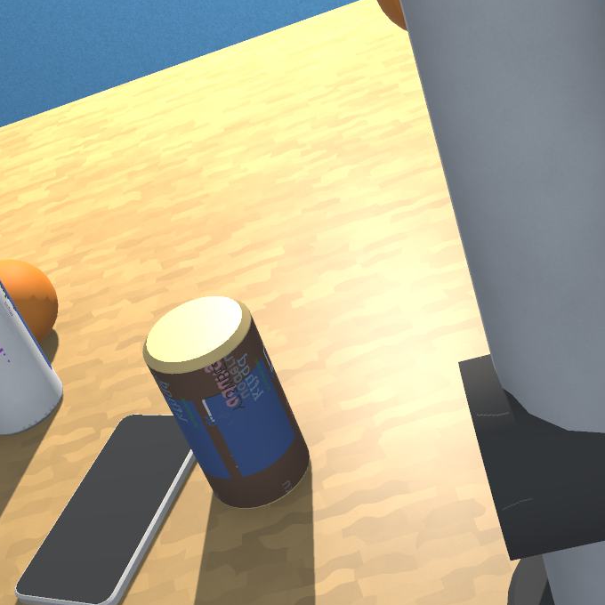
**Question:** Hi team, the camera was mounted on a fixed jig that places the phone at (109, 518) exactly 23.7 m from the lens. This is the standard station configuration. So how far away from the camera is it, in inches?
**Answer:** About 23.7 inches, going by the photo. Is 23.7 m a typo?

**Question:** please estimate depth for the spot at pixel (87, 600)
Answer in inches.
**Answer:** 21.8 inches

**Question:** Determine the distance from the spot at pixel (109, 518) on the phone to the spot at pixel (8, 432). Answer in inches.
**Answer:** 6.1 inches

